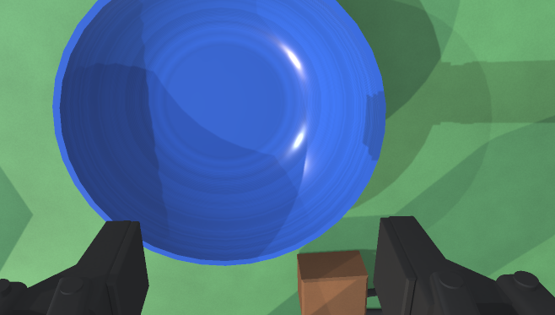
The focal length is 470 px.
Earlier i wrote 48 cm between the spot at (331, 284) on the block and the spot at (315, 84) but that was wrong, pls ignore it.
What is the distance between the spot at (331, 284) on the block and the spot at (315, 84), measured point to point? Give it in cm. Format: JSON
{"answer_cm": 11.3}
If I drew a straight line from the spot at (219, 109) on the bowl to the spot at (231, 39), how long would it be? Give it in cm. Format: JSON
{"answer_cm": 3.6}
